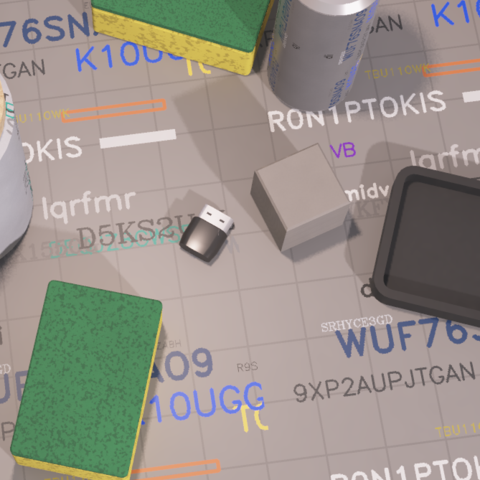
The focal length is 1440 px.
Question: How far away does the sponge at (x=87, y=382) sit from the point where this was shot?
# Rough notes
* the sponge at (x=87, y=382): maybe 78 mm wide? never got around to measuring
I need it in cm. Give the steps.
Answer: Physical span ≈ 6.6 cm
Edge pixels: (28, 370), (146, 394)
Span in pixels = √((146 - 28)² + (394 - 370)²) = 120 px
Depth = focal length × physical span / span in pixels = 1440 × 6.6 / 120 = 79.2 cm
